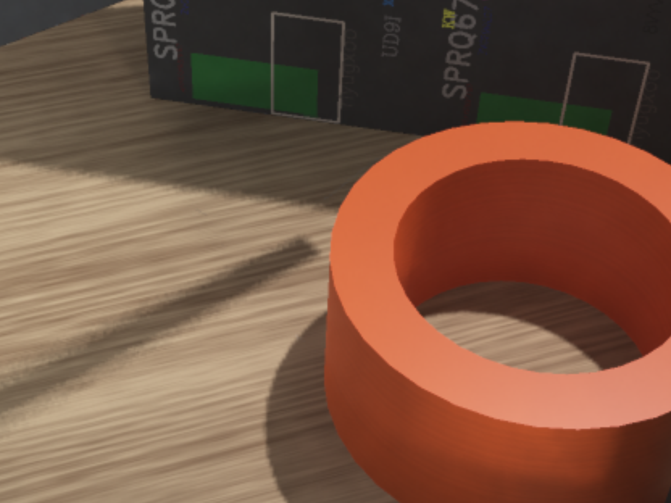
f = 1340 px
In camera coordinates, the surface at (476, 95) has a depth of 0.428m.
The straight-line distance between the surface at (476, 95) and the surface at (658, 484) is 0.15m.
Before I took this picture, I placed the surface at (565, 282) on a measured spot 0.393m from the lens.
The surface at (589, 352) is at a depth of 0.379m.
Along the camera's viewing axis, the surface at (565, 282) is 0.393m out.
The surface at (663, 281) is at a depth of 0.358m.
